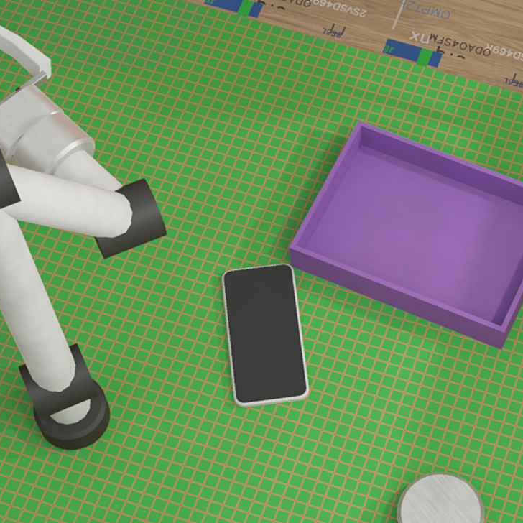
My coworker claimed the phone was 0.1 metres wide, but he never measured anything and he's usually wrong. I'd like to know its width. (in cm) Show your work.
Depth ~ 163.0 cm
Opposite edges: (228, 339), (301, 330)
Size in pixels = sqrt((301 - 228)**2 + (339 - 330)**2) = 74 px
Focal length ~ 1570 px
Actual size = depth * size in pixels / focal length = 163.0 * 74 / 1570 = 7.7 cm
